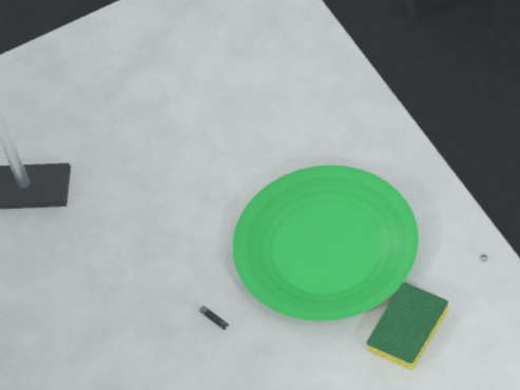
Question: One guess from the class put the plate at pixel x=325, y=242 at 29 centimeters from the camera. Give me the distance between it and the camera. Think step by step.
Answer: Physical span: about 24.7 cm
Edge pixels: (232, 242), (418, 242)
Apparent span = 418 - 232 = 186 px
Focal length: about 1730 px
Distance = focal length * physical span / apparent span = 1730 * 24.7 / 186 = 229.7 cm
